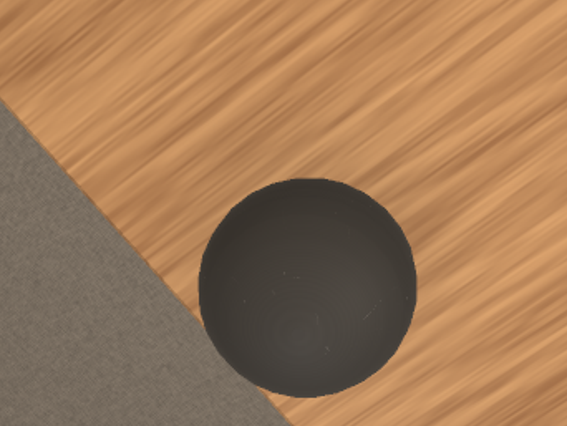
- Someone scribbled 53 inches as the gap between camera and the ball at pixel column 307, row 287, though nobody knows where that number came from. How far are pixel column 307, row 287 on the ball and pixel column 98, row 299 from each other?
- 42 inches
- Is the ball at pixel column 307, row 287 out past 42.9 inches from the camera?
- nope
